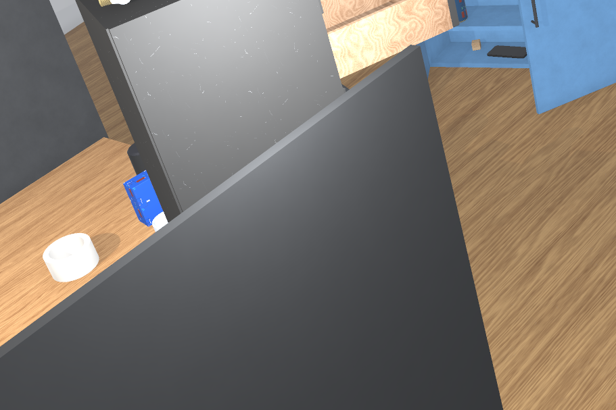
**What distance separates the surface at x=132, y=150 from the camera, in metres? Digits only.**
2.12

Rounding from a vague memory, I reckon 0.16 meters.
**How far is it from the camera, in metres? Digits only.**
2.12

